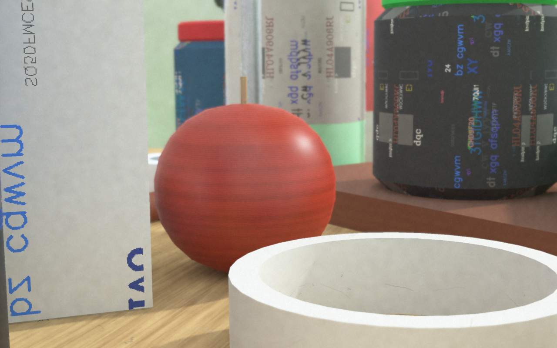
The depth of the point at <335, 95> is 0.477m.
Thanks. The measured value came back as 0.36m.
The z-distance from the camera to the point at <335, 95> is 0.36m.
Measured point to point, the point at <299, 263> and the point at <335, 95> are 0.19m apart.
